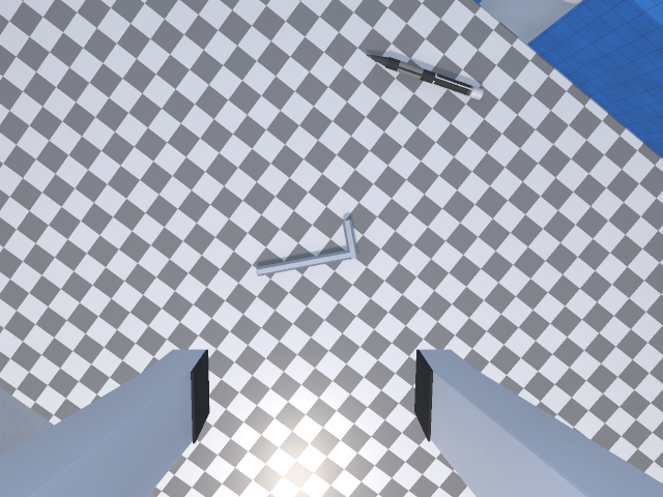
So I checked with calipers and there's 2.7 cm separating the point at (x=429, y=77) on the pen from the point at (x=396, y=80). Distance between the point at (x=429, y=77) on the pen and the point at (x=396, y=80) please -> Measured in 3D, the distance from the point at (x=429, y=77) on the pen to the point at (x=396, y=80) is 2.7 cm.
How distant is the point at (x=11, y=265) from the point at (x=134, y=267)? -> A straight line from the point at (x=134, y=267) to the point at (x=11, y=265) would be 10.5 cm long.
